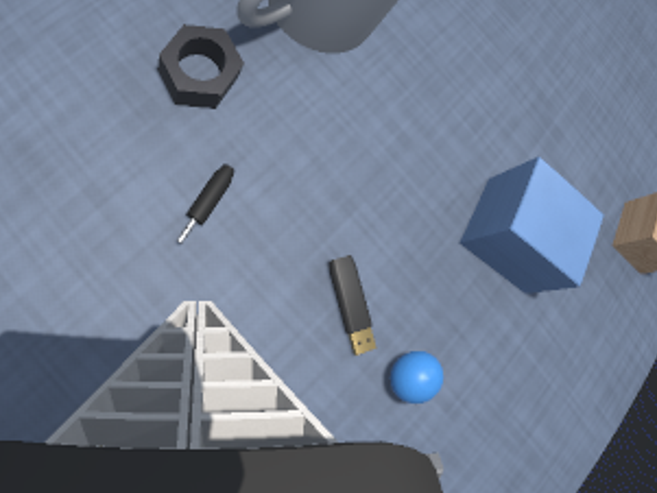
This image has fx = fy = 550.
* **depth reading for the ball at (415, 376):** 27.5 cm
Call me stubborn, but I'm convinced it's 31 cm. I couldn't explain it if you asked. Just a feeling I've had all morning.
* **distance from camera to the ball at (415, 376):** 27.5 cm
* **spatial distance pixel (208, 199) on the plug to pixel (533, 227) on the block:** 16.9 cm
